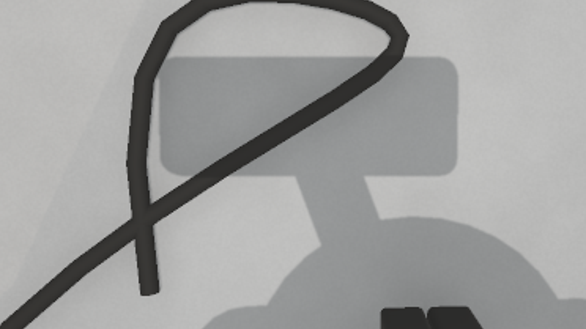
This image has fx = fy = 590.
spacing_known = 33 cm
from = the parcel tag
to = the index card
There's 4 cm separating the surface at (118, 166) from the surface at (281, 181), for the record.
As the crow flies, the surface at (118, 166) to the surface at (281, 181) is 4 cm.
